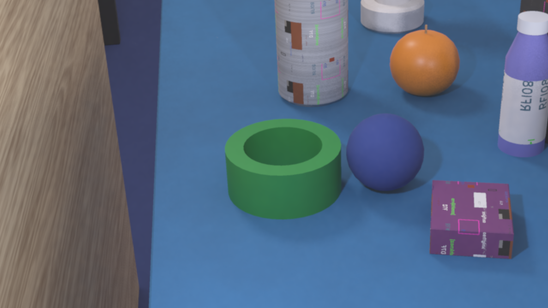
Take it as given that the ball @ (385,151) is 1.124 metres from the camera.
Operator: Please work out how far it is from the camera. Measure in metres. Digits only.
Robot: 1.124
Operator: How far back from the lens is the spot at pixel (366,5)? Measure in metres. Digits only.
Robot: 1.645
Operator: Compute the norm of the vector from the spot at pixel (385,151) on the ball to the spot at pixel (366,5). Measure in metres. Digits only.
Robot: 0.585
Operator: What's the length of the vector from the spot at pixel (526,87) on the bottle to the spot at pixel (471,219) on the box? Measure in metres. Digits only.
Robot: 0.236
